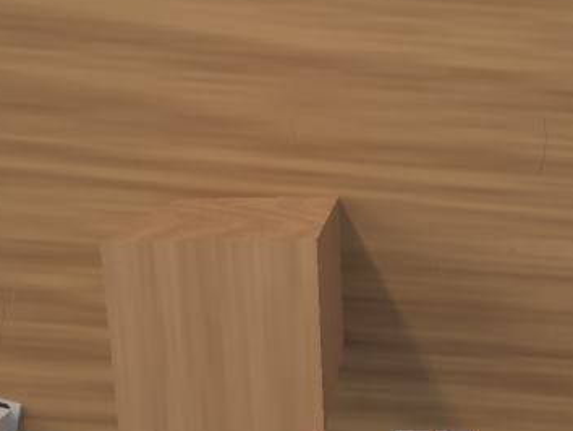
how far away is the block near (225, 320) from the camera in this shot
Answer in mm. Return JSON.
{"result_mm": 108}
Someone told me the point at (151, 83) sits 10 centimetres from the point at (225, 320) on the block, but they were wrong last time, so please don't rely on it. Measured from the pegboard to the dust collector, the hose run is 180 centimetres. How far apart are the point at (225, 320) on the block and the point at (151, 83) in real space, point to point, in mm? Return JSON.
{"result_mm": 60}
